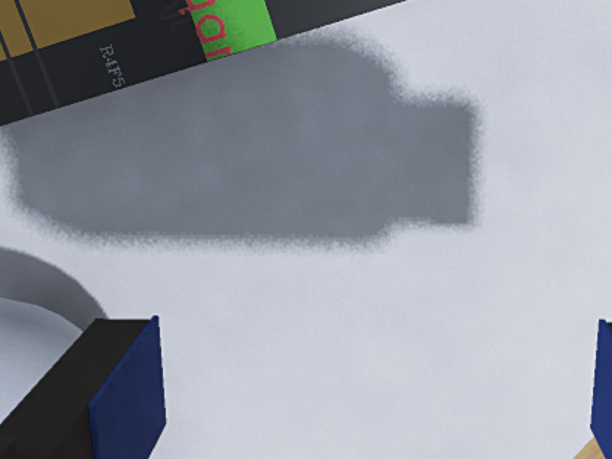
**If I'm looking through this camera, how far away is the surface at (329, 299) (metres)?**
around 0.218 m

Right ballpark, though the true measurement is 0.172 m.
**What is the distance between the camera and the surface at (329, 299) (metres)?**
0.172 m

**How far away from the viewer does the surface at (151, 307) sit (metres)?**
around 0.178 m

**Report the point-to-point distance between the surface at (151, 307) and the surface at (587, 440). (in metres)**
around 0.104 m

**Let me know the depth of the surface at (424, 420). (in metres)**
around 0.177 m

